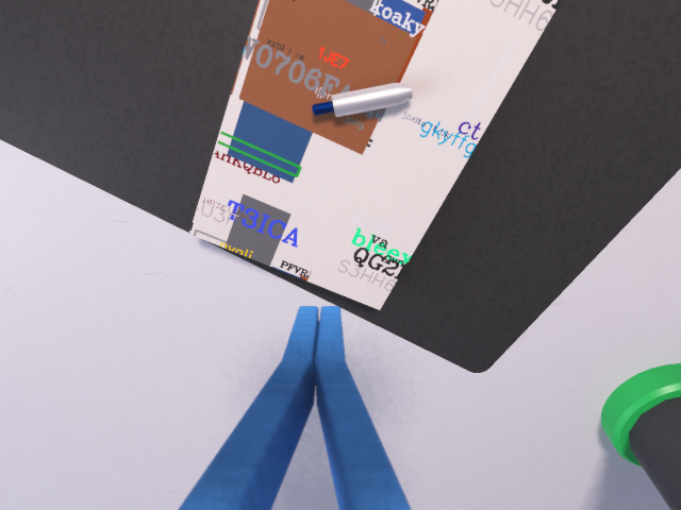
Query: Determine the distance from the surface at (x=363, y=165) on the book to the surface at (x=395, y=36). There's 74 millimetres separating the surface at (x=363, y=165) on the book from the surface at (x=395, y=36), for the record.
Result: 74 millimetres
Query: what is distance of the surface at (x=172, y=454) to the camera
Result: 427 millimetres
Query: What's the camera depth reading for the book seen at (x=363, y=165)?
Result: 262 millimetres
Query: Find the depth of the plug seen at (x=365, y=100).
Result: 233 millimetres
